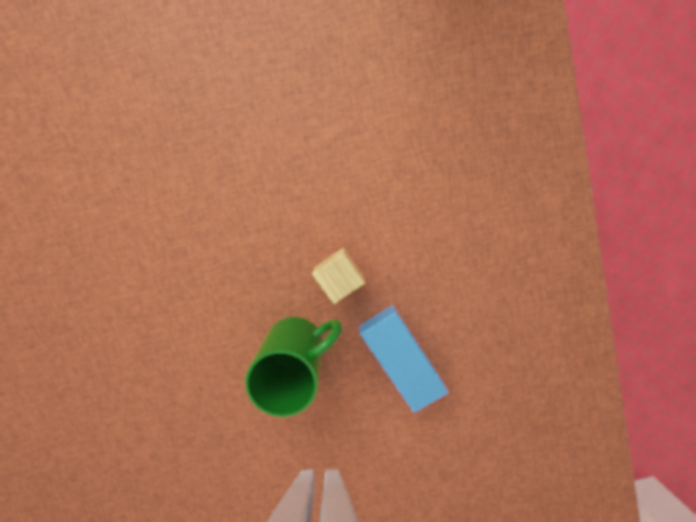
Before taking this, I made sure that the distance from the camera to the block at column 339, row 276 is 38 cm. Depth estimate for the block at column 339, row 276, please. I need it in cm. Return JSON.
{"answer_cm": 38}
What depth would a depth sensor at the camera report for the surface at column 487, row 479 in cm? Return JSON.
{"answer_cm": 47}
